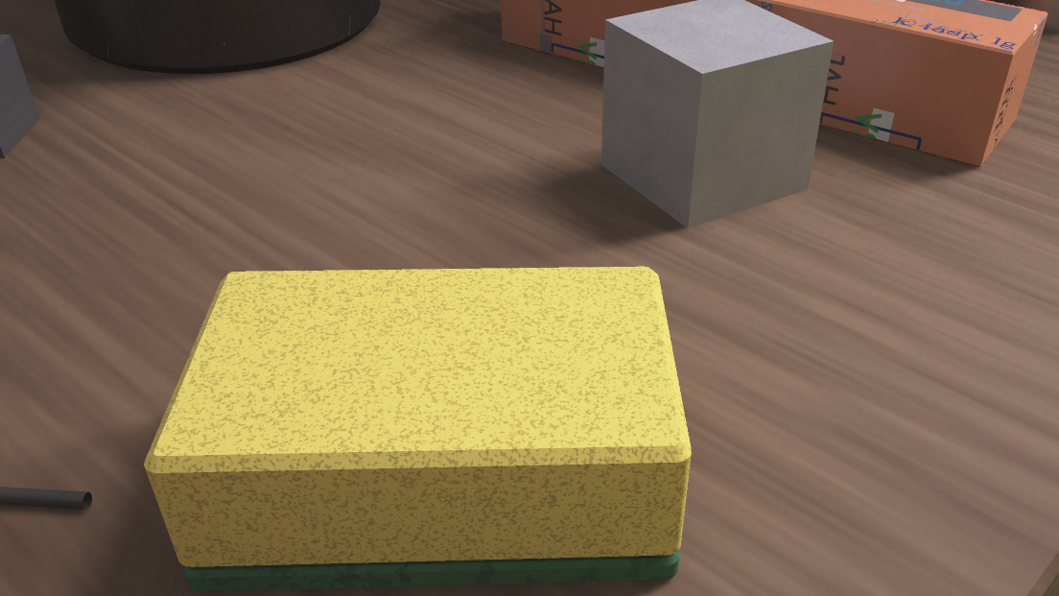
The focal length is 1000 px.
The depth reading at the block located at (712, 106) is 270 millimeters.
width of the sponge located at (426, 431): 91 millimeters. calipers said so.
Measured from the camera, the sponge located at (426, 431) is 172 millimeters away.
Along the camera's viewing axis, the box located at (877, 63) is 325 millimeters out.
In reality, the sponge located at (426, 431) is 91 millimeters wide.
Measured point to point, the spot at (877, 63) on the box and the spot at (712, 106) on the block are 86 millimeters apart.
